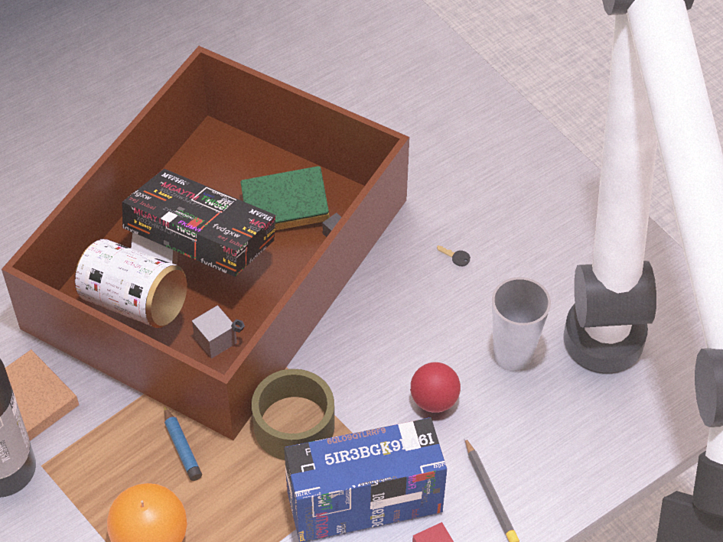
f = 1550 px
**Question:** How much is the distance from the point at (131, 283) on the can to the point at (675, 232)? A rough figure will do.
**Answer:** about 1.4 meters

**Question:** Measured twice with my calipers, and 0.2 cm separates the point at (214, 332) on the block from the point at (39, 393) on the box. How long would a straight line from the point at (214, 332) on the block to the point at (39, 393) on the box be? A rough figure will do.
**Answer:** Roughly 0.2 meters. The 0.2 cm figure must have the wrong number or unit.

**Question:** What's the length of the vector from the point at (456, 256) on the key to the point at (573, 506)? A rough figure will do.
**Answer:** about 0.4 meters

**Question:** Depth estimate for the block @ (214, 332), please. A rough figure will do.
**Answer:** about 1.8 meters

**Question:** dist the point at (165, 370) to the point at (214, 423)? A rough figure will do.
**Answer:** about 0.1 meters

